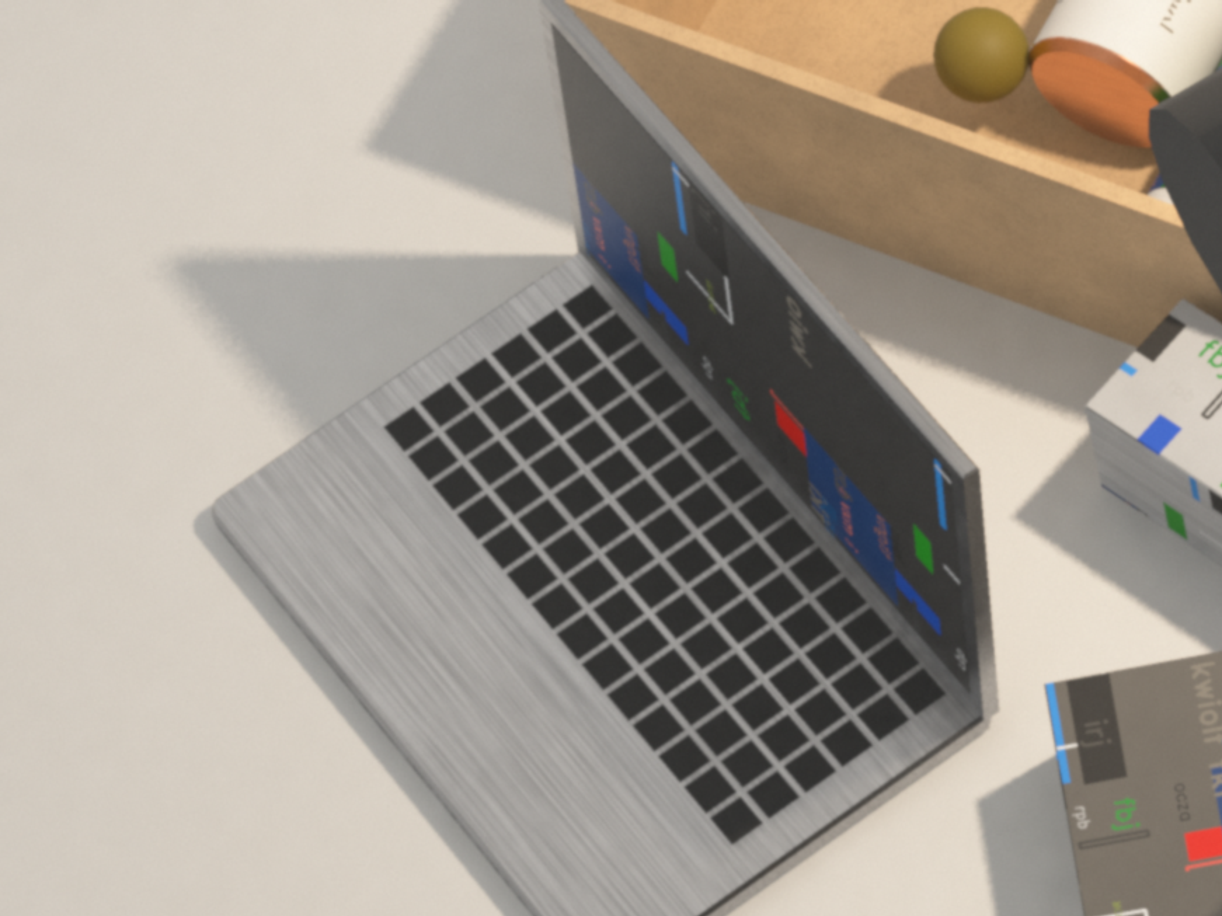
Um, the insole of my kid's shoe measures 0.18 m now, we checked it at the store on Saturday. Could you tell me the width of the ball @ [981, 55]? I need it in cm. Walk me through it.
Depth ≈ 322.4 cm
Edges: (947, 89), (1015, 21)
Apparent size = sqrt((1015 - 947)^2 + (89 - 21)^2) = 96 px
Focal length ≈ 7460 px
Physical size = depth * apparent size / focal length = 322.4 * 96 / 7460 = 4.1 cm
